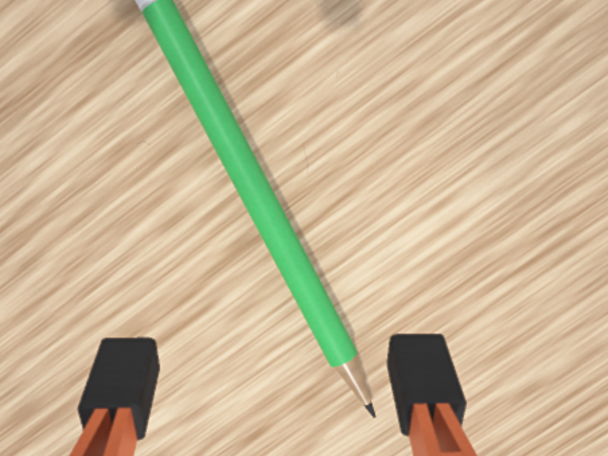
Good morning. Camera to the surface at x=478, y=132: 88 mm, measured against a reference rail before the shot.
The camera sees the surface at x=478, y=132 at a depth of 88 mm.
